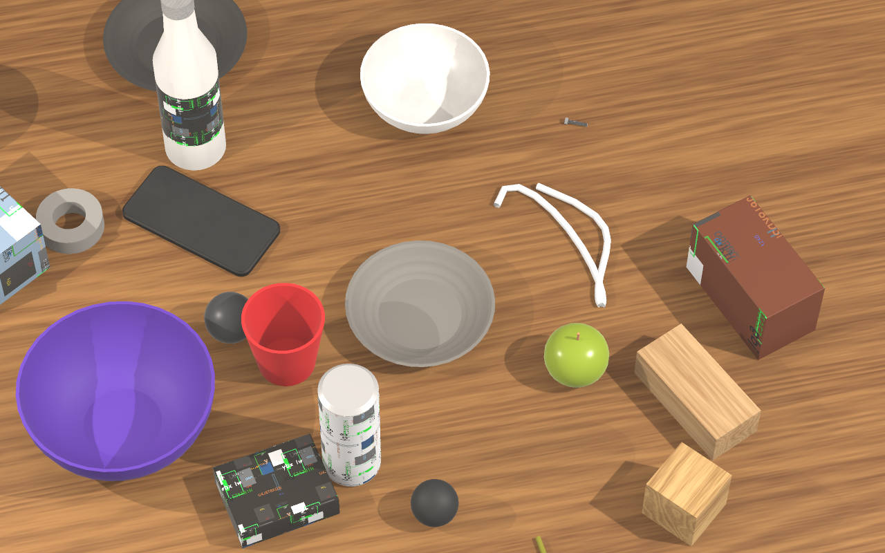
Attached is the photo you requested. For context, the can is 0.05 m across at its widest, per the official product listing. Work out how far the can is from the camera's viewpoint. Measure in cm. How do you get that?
Real size = 5.0 cm (your figure)
Edge pixels: (320, 426), (380, 423)
Size in the image = √((380 - 320)² + (426 - 423)²) = 60 px
Focal length ≈ 2610 px
Distance from the camera = focal length · real size / size in the image = 2610 · 5.0 / 60 = 217.5 cm
